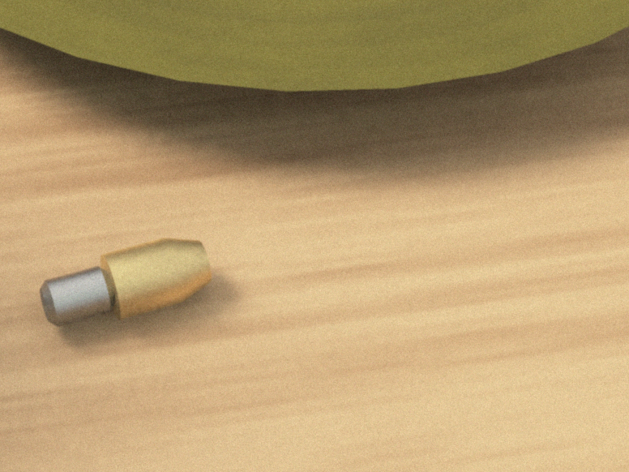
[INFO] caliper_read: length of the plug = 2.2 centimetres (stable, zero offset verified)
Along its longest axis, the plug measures 2.2 centimetres.
